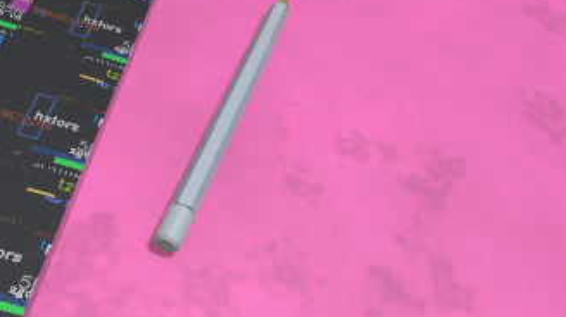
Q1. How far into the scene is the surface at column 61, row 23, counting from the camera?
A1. The surface at column 61, row 23 has a depth from the camera of 1.445 m.

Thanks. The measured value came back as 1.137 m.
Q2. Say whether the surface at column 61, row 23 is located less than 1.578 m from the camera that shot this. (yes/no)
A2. Yes

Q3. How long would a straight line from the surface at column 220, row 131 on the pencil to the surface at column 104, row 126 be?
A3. From the surface at column 220, row 131 on the pencil to the surface at column 104, row 126 it is 0.032 m.

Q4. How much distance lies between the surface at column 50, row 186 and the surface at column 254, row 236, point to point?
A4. In the real scene, the surface at column 50, row 186 and the surface at column 254, row 236 are separated by 0.846 m, point to point.

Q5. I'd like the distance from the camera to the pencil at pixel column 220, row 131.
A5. The distance from the camera to the pencil at pixel column 220, row 131 is 0.169 m.

